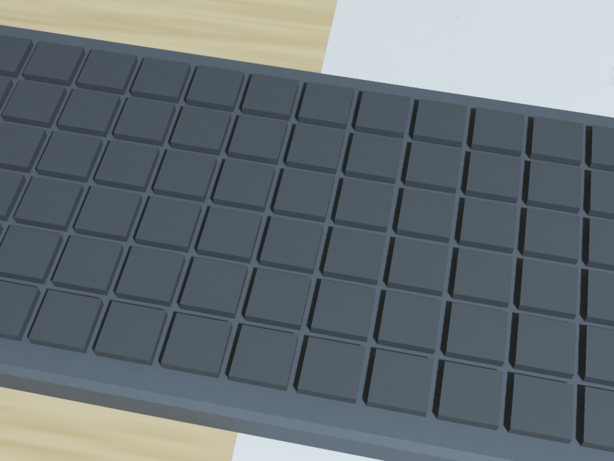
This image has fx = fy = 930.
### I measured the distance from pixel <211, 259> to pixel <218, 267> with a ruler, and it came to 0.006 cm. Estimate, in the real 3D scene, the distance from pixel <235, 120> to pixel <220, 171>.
0.022 m

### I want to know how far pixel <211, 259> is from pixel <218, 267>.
About 0.006 m, going by the photo. Is 0.006 cm a typo?

